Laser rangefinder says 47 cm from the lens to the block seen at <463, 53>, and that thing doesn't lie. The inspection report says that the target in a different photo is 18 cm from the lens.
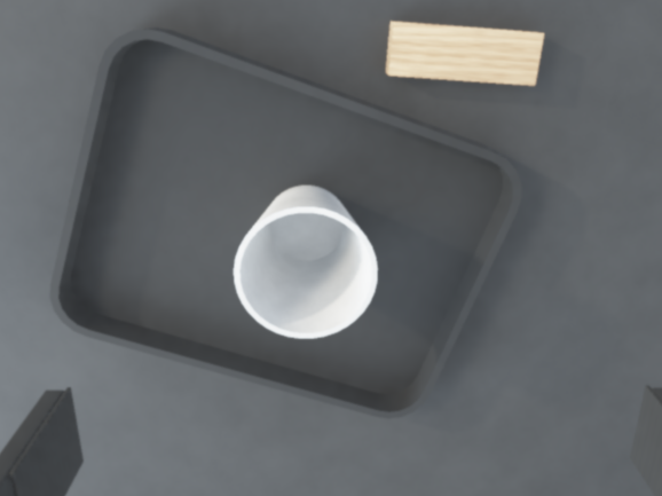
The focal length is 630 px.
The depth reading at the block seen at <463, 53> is 47 cm.
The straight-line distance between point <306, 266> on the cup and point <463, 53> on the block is 20.9 cm.
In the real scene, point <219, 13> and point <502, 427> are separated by 45.5 cm, point to point.
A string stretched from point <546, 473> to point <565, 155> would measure 33 cm.
